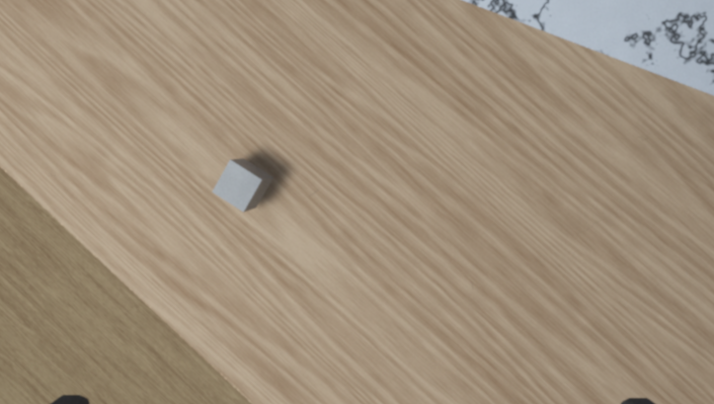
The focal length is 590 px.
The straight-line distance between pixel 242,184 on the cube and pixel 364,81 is 9 centimeters.
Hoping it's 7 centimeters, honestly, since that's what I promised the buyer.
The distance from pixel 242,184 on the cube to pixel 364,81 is 9 centimeters.
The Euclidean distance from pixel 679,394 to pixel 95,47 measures 40 centimeters.
